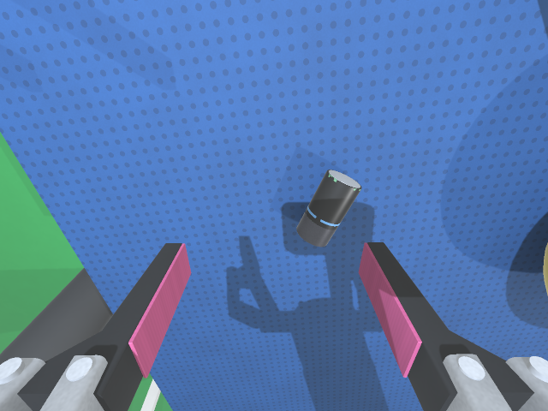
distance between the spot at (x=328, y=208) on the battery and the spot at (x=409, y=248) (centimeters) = 10
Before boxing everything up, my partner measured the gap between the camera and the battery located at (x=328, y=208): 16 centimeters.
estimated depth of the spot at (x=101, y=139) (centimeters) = 16.2
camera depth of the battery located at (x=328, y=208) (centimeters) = 16
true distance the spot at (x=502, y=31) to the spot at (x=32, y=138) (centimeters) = 29
